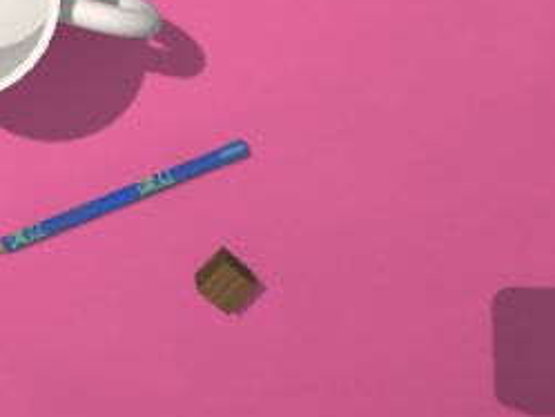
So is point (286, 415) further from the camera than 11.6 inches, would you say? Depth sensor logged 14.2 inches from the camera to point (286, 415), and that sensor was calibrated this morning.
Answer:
yes
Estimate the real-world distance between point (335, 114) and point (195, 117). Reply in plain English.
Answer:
2.1 inches
